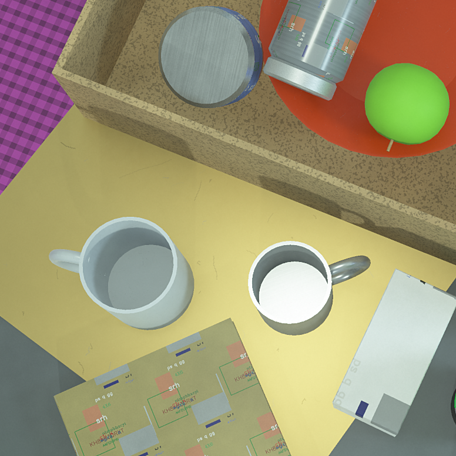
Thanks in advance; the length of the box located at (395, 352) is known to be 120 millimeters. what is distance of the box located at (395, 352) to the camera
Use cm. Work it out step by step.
Real span = 12.0 cm (given)
Edge pixels: (363, 421), (427, 283)
Span in the image = √((427 − 363)² + (421 − 283)²) = 152 px
Focal length ≈ 1180 px
Depth = focal length × real span ÷ span in the image = 1180 × 12.0 ÷ 152 = 93.2 cm
